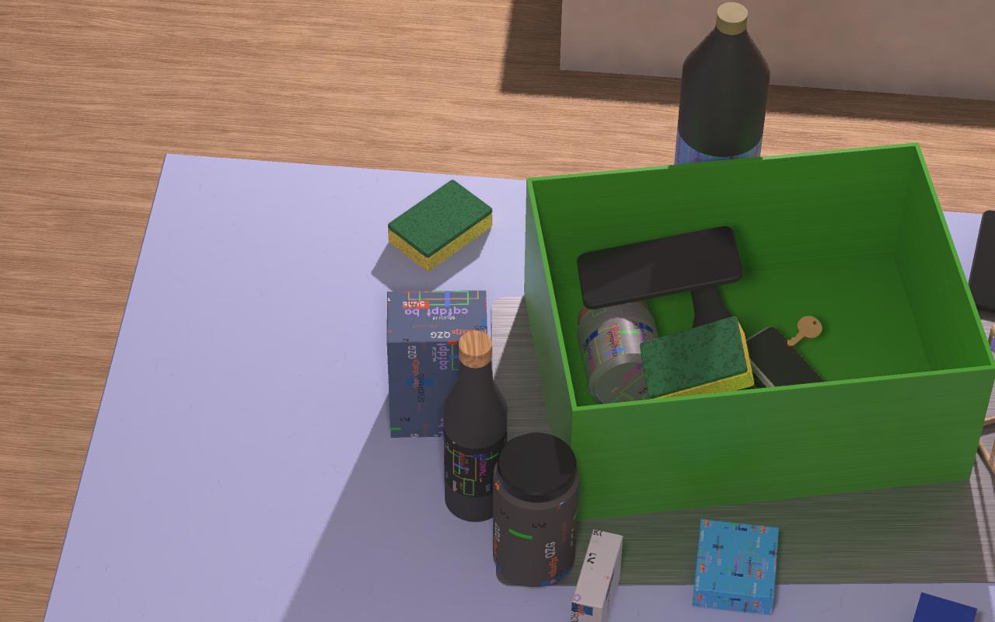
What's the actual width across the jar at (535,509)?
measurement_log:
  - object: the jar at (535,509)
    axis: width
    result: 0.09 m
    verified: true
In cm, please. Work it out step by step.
Real span ≈ 9.0 cm, as given
So the width is 9.0 cm.
